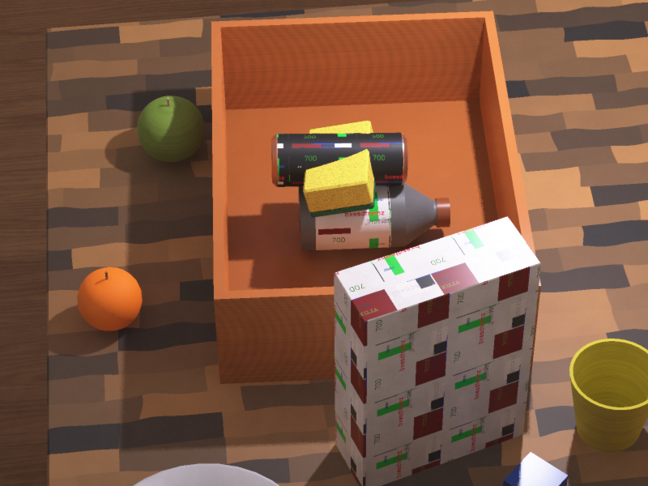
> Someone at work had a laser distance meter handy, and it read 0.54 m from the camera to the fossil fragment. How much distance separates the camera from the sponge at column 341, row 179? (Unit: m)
1.84 m.
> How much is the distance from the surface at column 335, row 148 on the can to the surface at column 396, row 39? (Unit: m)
0.21 m.
